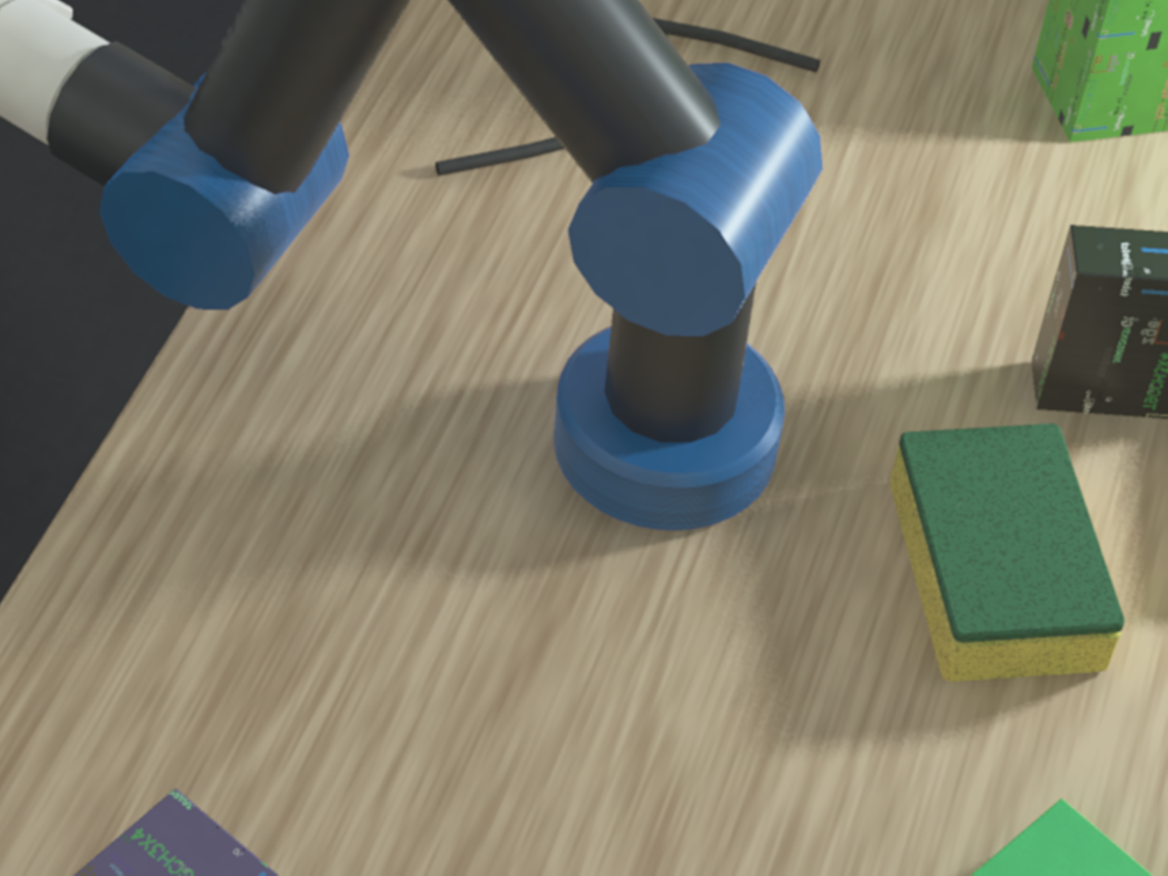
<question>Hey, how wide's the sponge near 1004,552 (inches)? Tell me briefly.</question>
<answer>2.8 inches or so.</answer>
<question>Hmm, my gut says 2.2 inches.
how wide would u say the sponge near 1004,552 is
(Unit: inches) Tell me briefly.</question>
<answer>About 2.8 inches.</answer>
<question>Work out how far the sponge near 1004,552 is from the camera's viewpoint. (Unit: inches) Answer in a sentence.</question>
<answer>The depth is 37.8 inches.</answer>
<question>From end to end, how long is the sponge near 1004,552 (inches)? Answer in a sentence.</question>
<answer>It's about 4.1 inches long.</answer>
